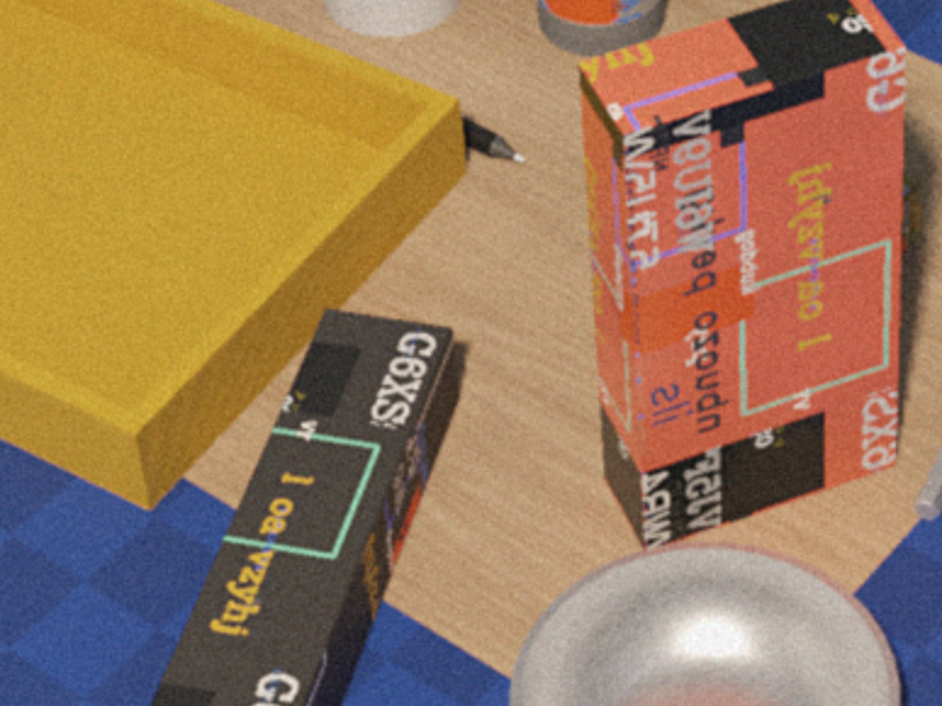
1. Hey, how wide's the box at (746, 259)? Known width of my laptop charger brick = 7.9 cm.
9.6 cm.
